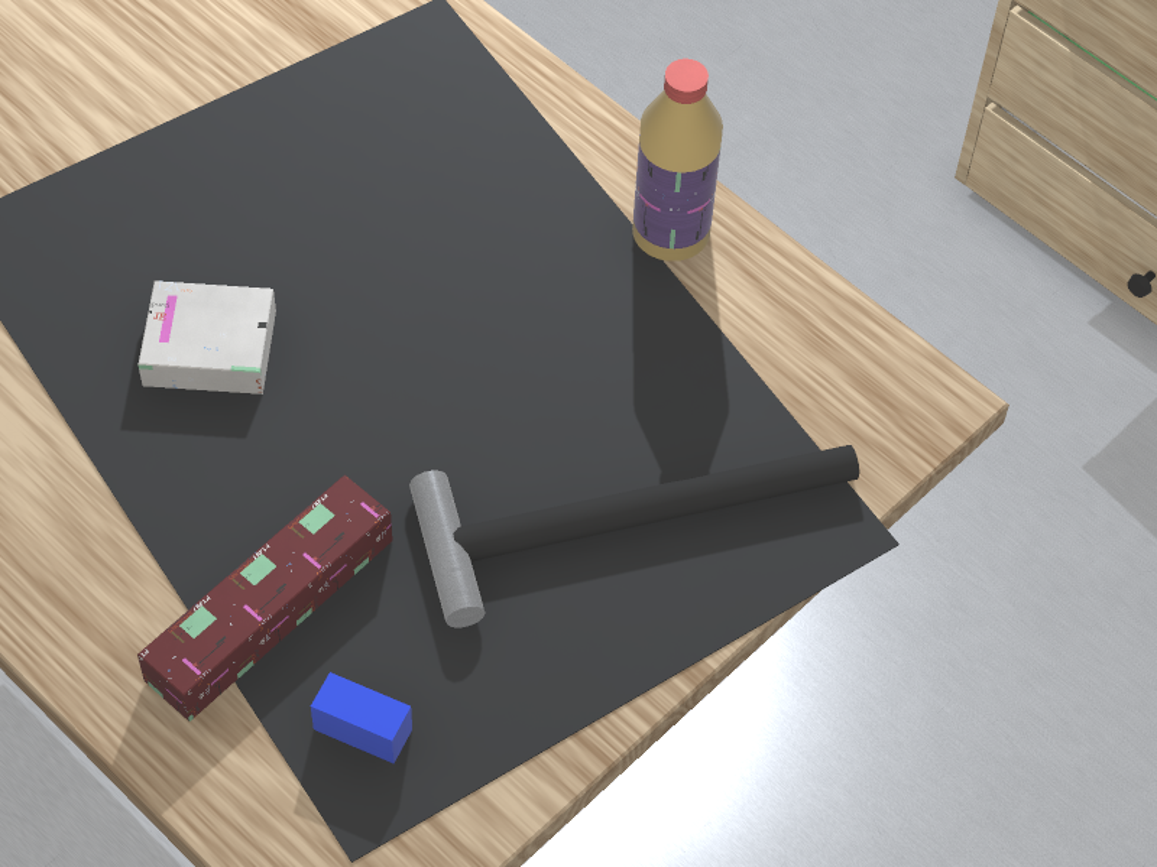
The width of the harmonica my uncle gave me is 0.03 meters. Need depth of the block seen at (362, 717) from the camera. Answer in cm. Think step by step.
True size ≈ 3.8 cm
Edge pixels: (350, 743), (372, 691)
Size in pixels = √((372 - 350)² + (743 - 691)²) = 56 px
Focal length ≈ 2470 px
Depth = focal length · true size / size in pixels = 2470 · 3.8 / 56 = 167.6 cm
